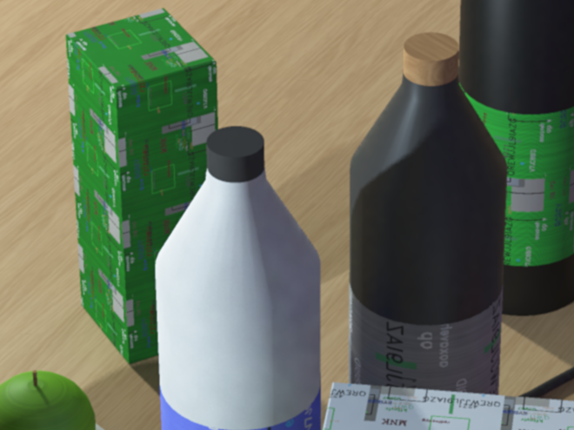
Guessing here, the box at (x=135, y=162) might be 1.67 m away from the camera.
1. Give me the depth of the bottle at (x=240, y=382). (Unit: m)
approximately 1.6 m
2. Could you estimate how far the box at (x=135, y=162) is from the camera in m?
approximately 1.84 m
